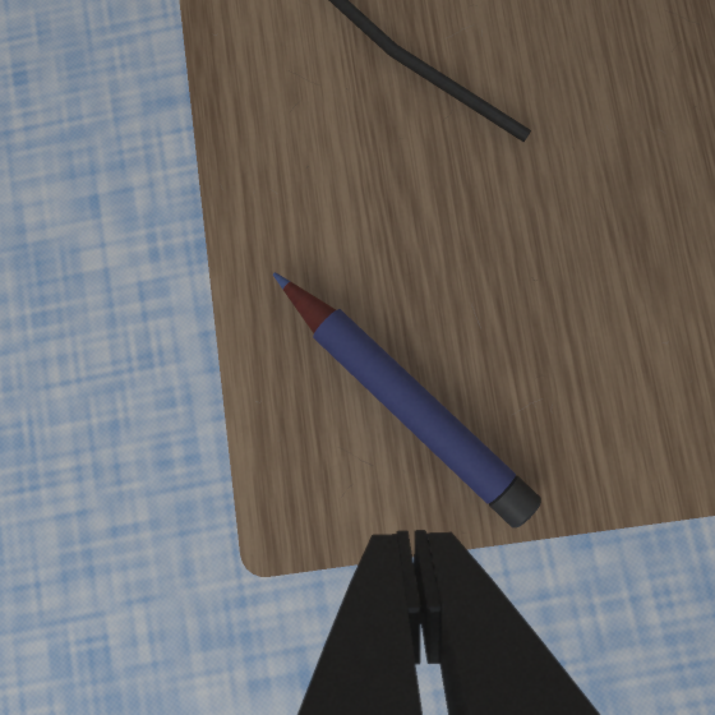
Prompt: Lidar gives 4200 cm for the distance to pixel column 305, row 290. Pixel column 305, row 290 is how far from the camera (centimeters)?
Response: 4200 cm can't be right. It looks like about 24.9 cm.

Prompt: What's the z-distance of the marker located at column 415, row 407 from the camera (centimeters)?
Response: ~22.6 cm

